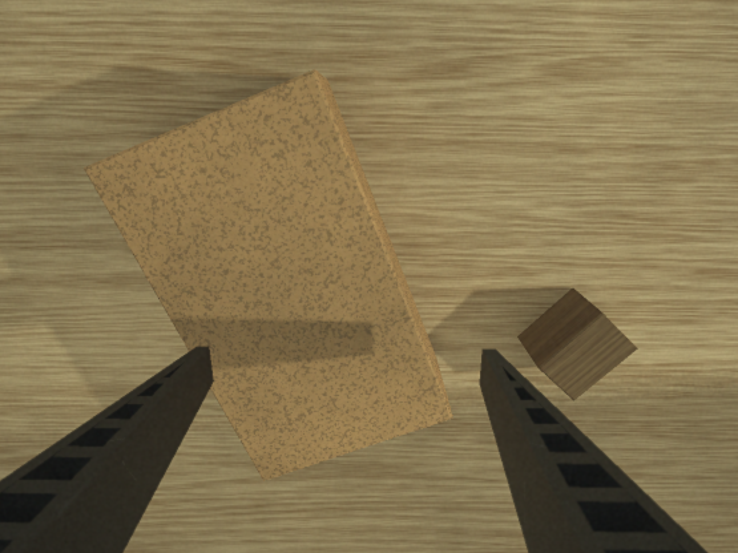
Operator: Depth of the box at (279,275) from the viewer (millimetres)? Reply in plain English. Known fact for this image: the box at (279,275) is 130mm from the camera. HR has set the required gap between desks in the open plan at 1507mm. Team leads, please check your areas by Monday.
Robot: Depth: 130 millimeters.
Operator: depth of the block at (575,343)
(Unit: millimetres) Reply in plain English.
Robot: 154 millimeters from the camera.
